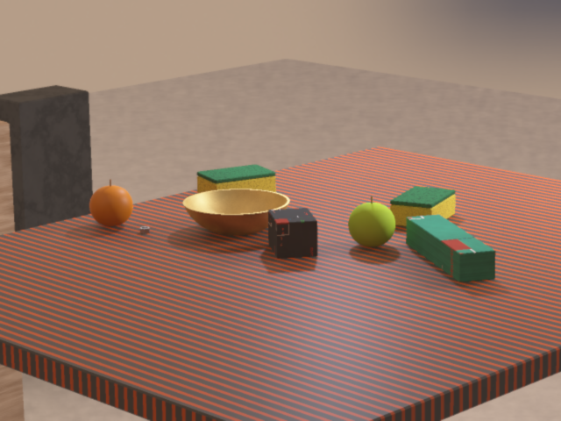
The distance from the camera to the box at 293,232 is 7.4 feet.
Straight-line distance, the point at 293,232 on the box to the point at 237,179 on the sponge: 1.1 feet.
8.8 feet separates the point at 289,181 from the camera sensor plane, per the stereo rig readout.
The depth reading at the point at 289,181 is 8.8 feet.
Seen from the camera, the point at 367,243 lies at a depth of 7.5 feet.
